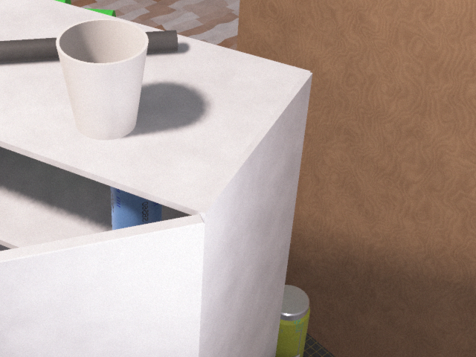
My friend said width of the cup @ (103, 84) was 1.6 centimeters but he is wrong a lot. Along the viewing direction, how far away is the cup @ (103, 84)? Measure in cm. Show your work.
Real size ~ 7.7 cm
Endpoints: (67, 87), (143, 69)
Apparent size = sqrt((143 - 67)**2 + (87 - 69)**2) = 78 px
Focal length ~ 860 px
Distance from the camera = focal length * real size / apparent size = 860 * 7.7 / 78 = 84.9 cm
